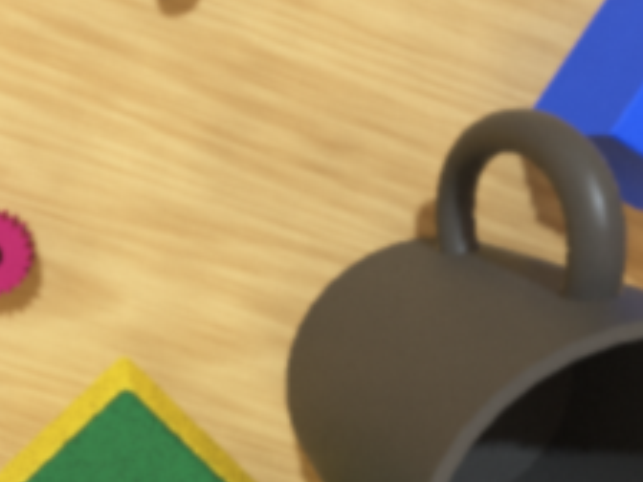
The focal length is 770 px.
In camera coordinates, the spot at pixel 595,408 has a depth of 25.4 centimeters.
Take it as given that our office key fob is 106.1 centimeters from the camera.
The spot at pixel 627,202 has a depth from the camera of 26.3 centimeters.
